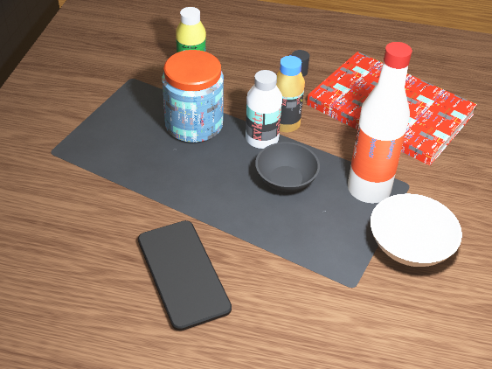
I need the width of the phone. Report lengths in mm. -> Probably around 73 mm.
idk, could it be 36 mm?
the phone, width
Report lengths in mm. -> Somewhere near 73 mm.
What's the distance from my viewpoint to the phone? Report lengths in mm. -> Depth: 876 mm.
